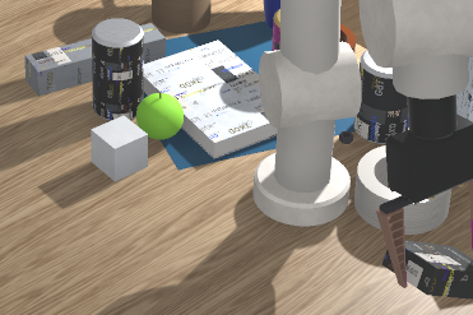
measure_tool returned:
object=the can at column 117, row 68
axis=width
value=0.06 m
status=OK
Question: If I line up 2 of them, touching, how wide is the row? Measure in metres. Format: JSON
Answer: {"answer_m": 0.12}

